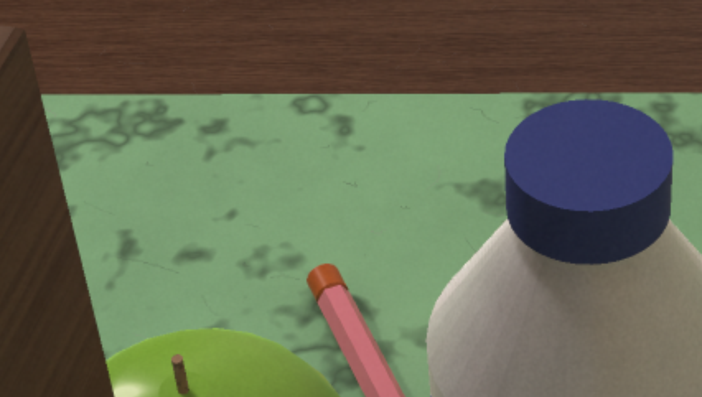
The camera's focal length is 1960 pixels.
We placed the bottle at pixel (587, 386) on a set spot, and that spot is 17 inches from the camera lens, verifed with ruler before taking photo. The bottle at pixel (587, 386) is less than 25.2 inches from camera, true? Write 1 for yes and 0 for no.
1
